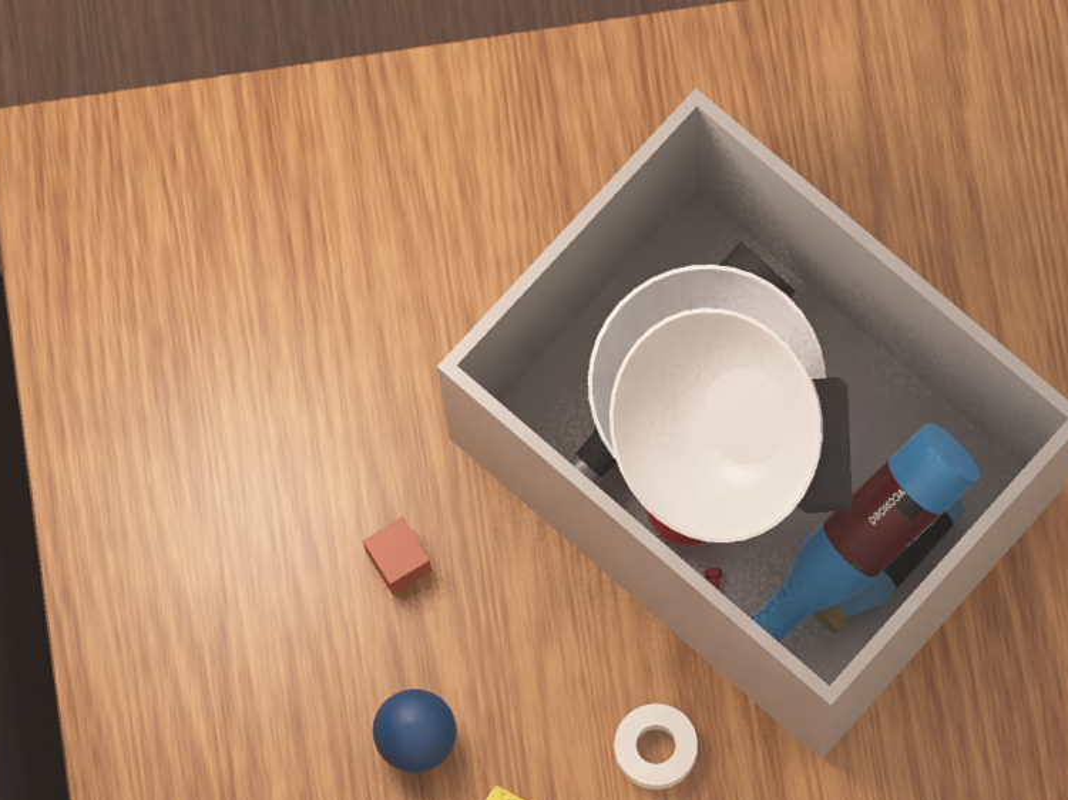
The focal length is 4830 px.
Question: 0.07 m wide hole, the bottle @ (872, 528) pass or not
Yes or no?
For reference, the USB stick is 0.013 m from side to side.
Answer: Yes

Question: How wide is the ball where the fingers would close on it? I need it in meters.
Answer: Approximately 0.07 m

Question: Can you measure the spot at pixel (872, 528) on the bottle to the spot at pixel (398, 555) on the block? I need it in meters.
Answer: Approximately 0.39 m

